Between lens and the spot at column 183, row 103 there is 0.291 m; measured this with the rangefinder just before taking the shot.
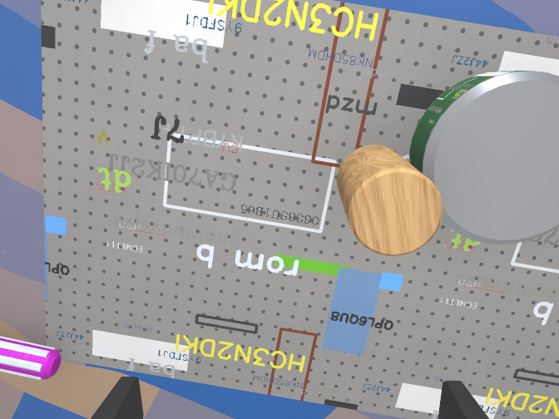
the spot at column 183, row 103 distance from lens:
0.291 m
